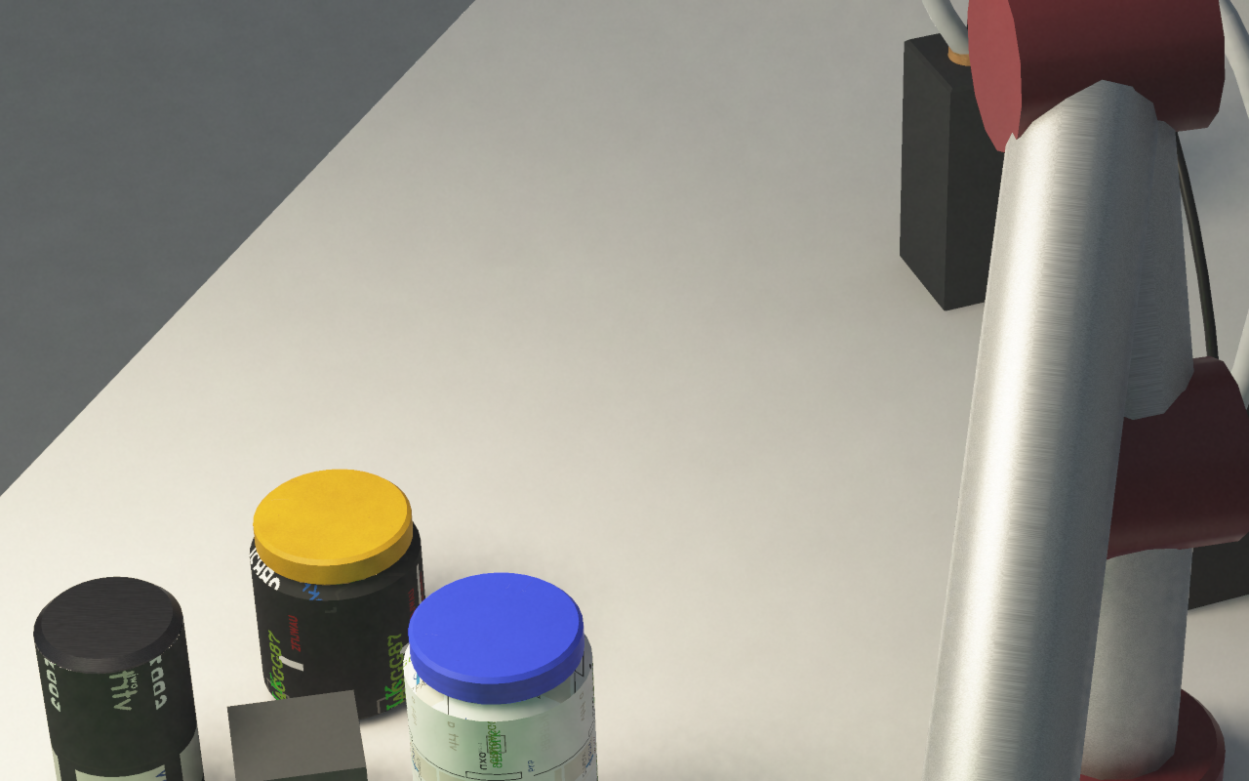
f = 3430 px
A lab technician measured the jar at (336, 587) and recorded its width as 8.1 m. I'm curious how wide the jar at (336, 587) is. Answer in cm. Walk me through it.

8.1 m can't be right, so I'll go by the picture.
Distance from the camera ≈ 161.7 cm
Edge pixels: (255, 601), (424, 588)
Apparent span = √((424 - 255)² + (601 - 588)²) = 169 px
Physical span = distance from the camera × apparent span / focal length = 161.7 × 169 / 3430 = 8.0 cm
